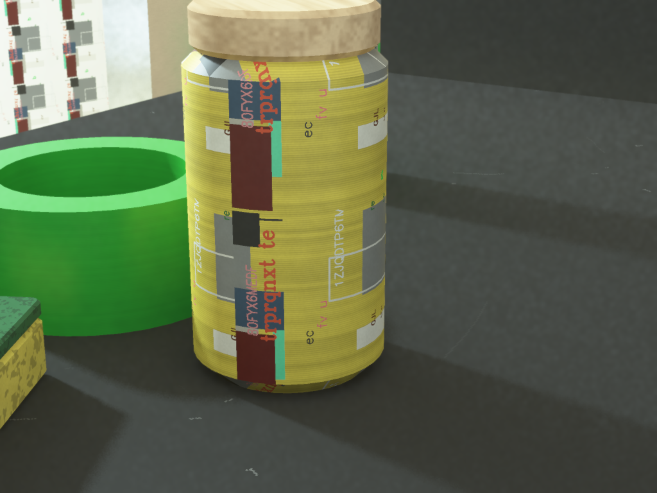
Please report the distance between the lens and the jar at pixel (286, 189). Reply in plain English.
That's 35 cm.
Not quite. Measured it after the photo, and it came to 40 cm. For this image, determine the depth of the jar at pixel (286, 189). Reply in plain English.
Depth: 40 cm.
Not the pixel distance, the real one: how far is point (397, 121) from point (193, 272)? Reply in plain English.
45.2 cm
